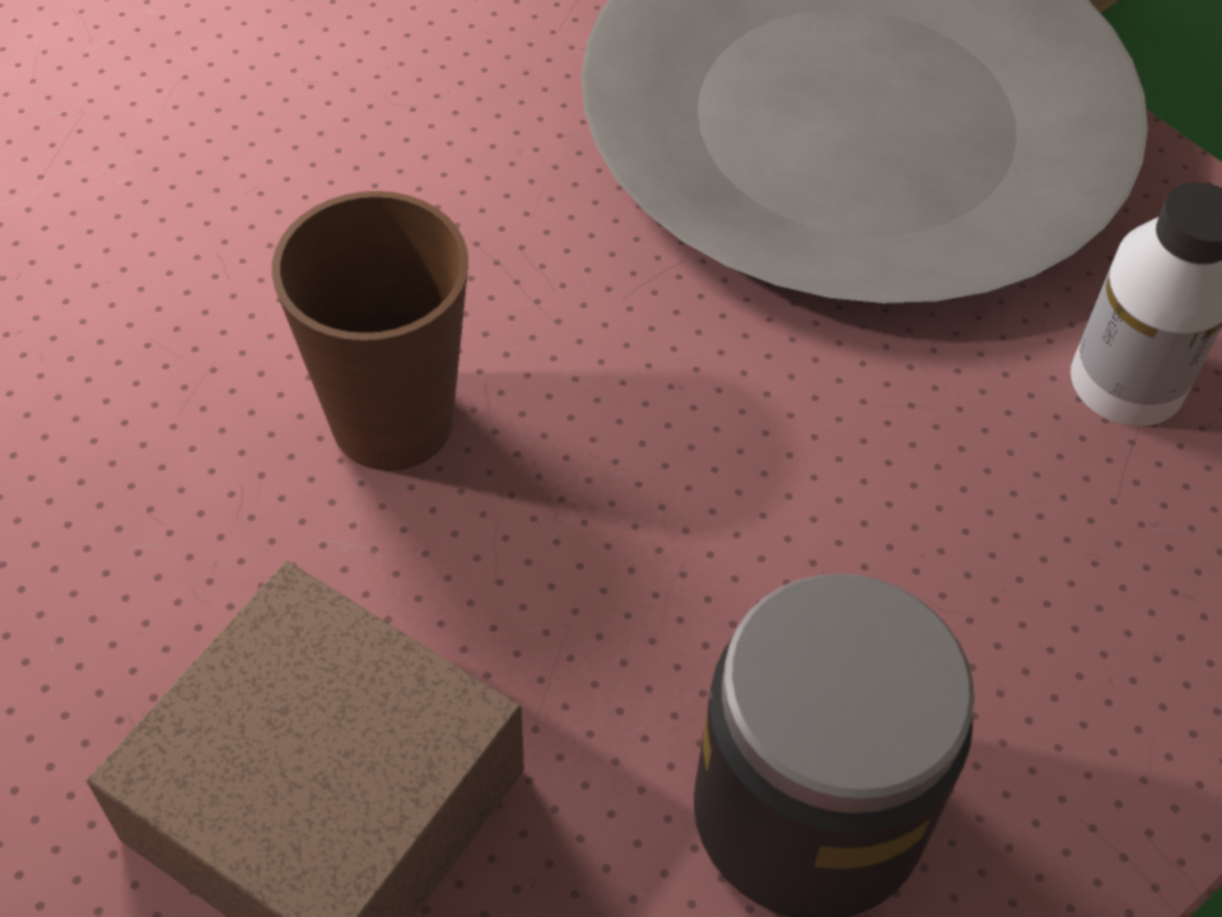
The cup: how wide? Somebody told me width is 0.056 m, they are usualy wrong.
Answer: 0.067 m
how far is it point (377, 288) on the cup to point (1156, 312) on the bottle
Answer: 0.303 m
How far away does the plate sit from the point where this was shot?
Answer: 0.789 m
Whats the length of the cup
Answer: 0.11 m
